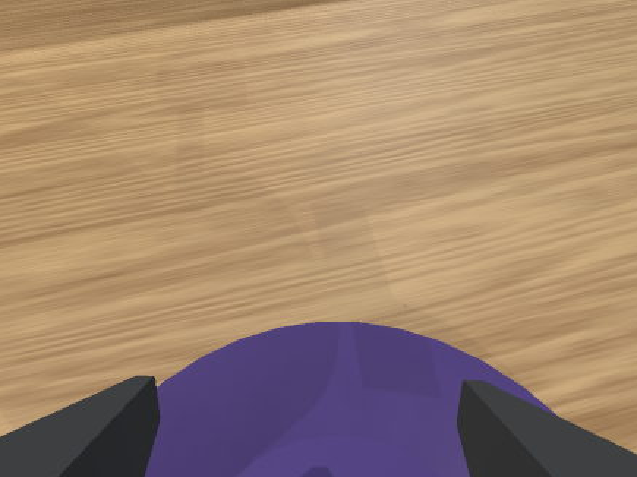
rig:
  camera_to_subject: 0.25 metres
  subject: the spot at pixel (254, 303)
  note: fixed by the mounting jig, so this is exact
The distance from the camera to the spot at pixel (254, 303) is 0.25 metres.
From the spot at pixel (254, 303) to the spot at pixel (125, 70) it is 0.31 metres.
